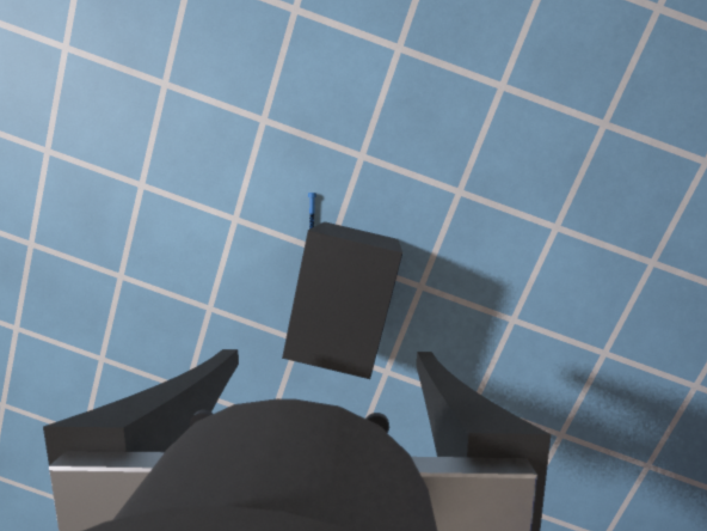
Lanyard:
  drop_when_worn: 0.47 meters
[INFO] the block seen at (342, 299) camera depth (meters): 0.18
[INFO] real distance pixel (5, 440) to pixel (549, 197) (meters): 0.39
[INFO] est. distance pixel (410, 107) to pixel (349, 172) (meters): 0.05
